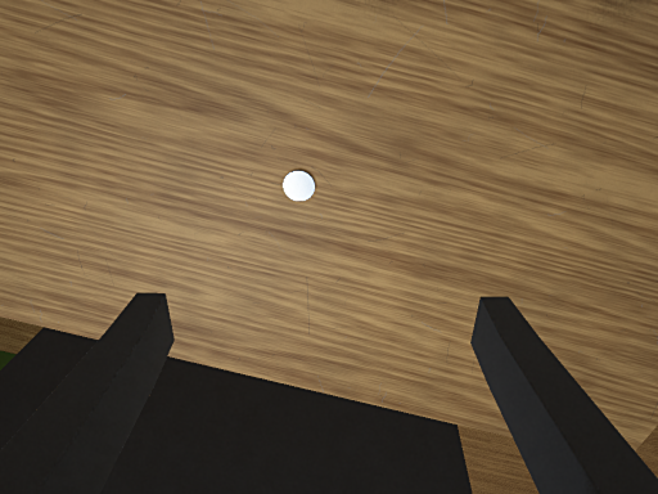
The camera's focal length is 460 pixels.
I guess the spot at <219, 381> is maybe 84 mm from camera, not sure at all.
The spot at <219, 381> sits 815 mm from the camera.
